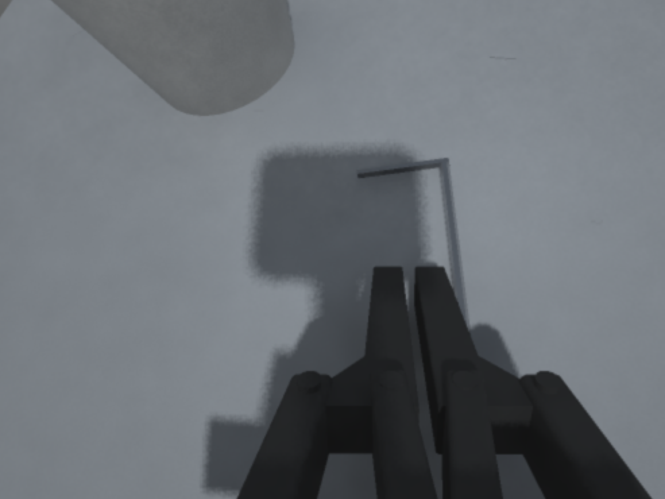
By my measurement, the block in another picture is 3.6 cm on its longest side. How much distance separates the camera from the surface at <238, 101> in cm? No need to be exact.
19
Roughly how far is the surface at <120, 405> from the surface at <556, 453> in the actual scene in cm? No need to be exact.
12
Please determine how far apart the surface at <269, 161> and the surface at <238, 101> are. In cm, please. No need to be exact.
3
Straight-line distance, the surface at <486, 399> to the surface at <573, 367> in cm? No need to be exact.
5
